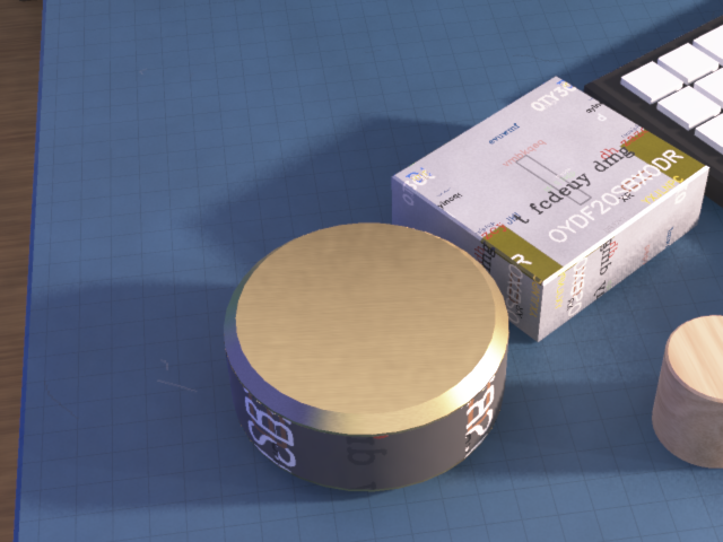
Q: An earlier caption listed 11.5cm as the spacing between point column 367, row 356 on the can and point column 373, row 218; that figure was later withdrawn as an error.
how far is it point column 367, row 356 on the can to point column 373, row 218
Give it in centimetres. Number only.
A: 10.1
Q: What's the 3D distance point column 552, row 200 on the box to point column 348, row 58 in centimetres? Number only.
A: 14
